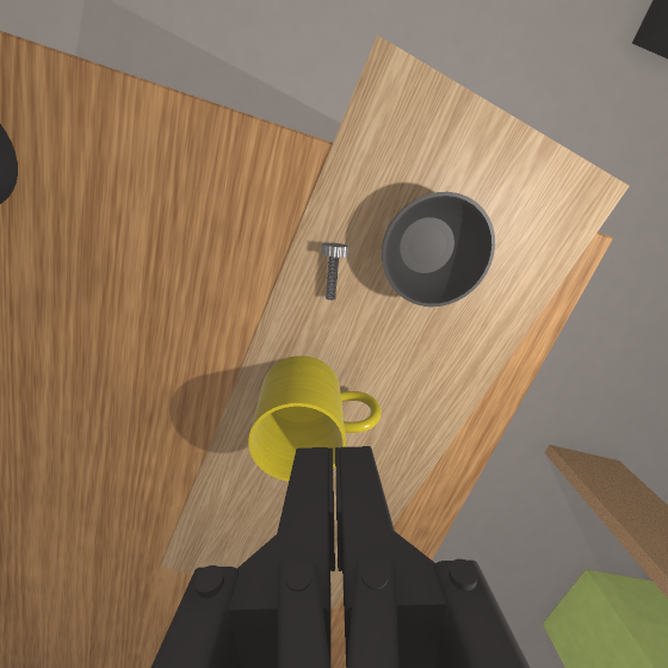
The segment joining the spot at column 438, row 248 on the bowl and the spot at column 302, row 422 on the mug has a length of 23.2 cm.
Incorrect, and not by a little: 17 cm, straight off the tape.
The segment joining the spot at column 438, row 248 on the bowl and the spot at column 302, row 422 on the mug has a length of 17 cm.
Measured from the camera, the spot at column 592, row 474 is 110.7 cm away.
